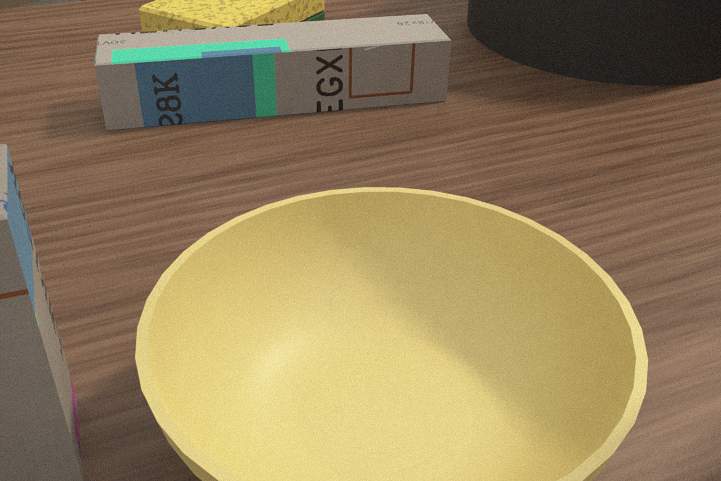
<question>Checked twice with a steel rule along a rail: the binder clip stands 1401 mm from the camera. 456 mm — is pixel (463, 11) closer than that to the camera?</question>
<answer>nope</answer>
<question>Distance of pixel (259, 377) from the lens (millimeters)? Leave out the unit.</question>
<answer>247</answer>
